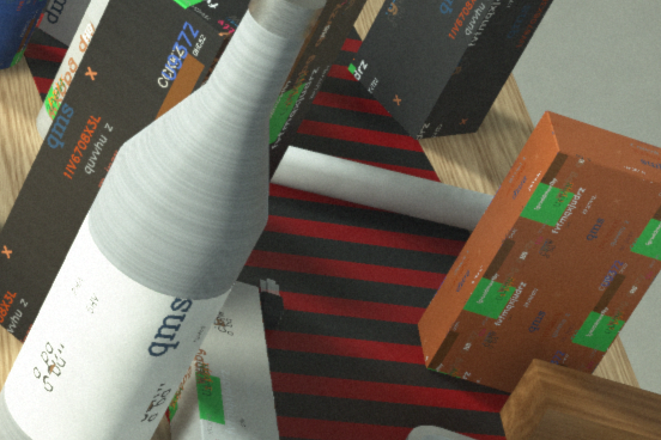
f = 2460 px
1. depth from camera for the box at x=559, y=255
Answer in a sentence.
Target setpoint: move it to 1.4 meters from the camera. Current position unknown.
I'd say 1.397 meters.
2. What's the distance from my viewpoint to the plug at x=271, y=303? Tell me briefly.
1.397 meters or so.
